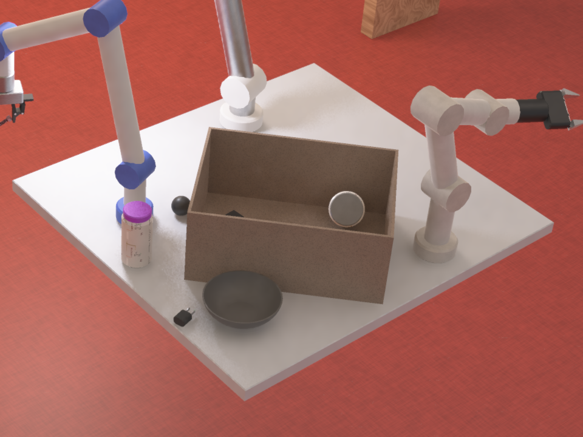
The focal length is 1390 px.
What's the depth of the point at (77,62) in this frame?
4.8m
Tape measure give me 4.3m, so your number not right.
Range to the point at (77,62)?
4.3m
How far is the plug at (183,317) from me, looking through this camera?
2.4m
